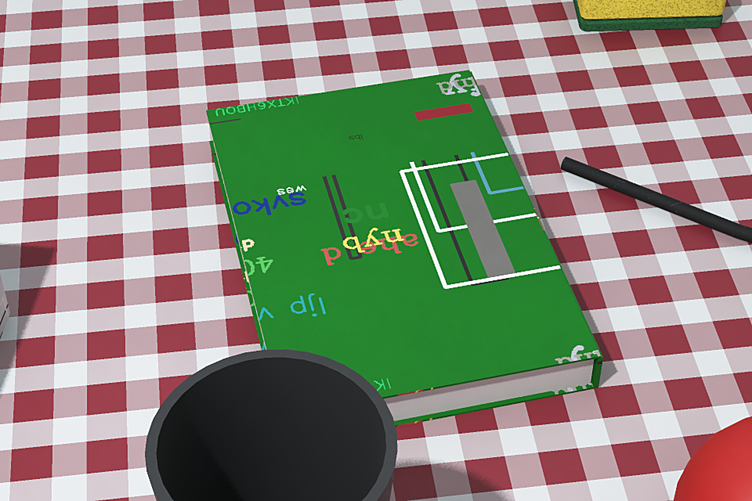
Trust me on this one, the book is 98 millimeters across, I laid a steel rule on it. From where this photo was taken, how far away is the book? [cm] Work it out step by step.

Real span ≈ 9.8 cm (given)
Opposite edges: (243, 279), (540, 222)
Span in pixels = √((540 - 243)² + (279 - 222)²) = 302 px
Focal length ≈ 1520 px
Distance from the camera = focal length · real span / span in pixels = 1520 · 9.8 / 302 = 49.3 cm
